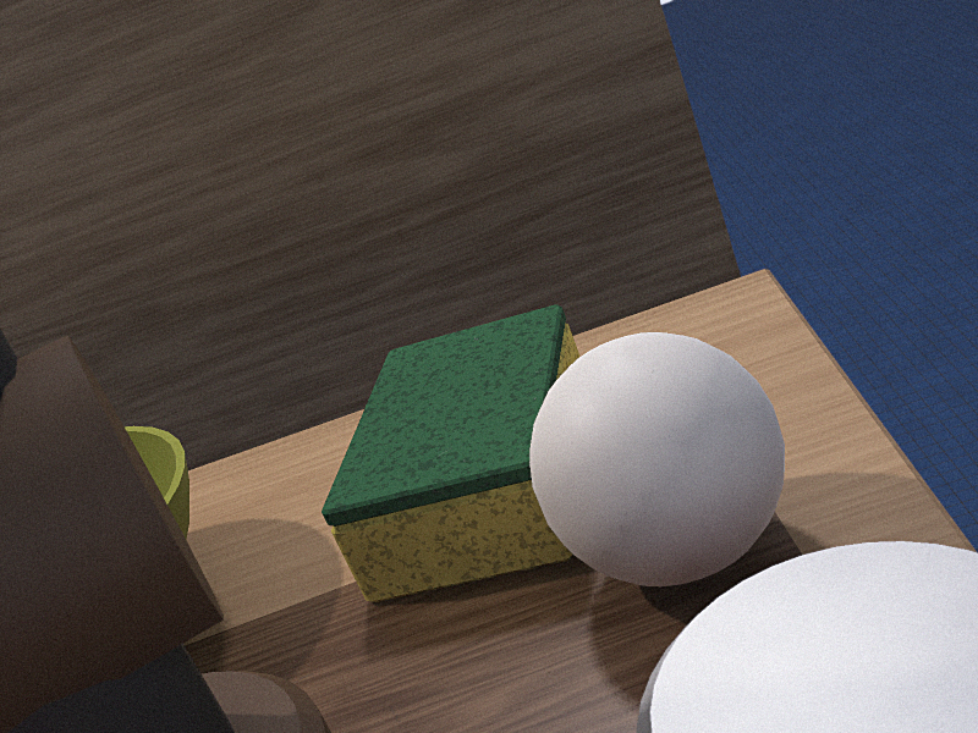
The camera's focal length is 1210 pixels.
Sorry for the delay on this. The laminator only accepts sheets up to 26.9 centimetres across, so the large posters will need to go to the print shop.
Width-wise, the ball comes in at 6.2 centimetres.
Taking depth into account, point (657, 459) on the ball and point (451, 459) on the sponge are 8 centimetres apart.
